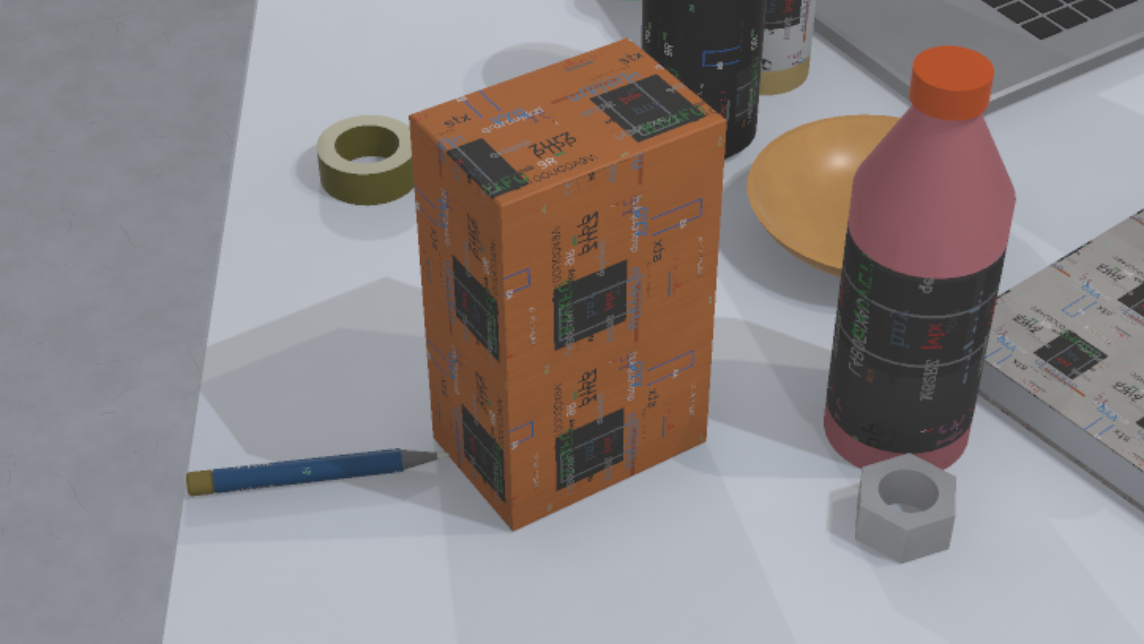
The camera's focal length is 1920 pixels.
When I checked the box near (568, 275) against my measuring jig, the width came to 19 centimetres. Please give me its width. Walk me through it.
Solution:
Actual size ≈ 19.0 cm (as stated)
There's nothing to calculate: the width is 19.0 cm.
